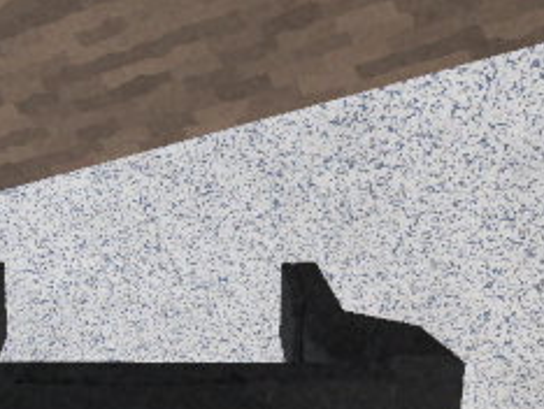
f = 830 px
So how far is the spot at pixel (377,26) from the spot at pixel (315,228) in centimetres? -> Straight line: 14.2 centimeters.
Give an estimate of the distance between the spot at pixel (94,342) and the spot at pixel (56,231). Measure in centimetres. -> Roughly 10.6 centimeters in a straight line.
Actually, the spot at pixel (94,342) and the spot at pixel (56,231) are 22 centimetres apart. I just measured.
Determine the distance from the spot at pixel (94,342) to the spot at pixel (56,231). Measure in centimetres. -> 22 centimeters, going by the figure you gave.
